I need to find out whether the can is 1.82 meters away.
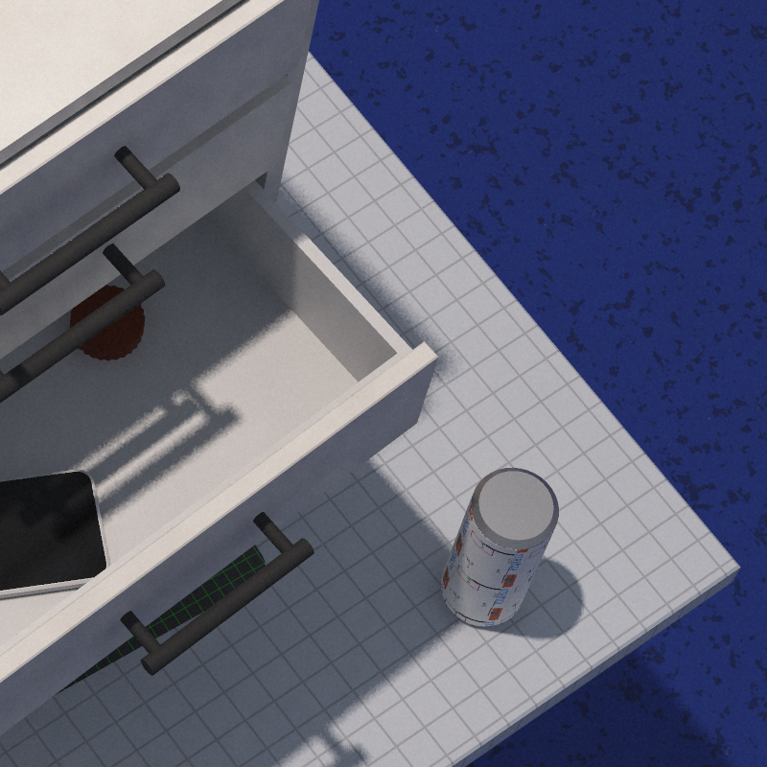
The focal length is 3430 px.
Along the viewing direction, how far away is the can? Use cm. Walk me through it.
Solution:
Physical span ≈ 5.2 cm
Edge pixels: (459, 530), (538, 564)
Span in pixels = √((538 − 459)² + (564 − 530)²) = 86 px
Distance = focal length × physical span / span in pixels = 3430 × 5.2 / 86 = 207.4 cm
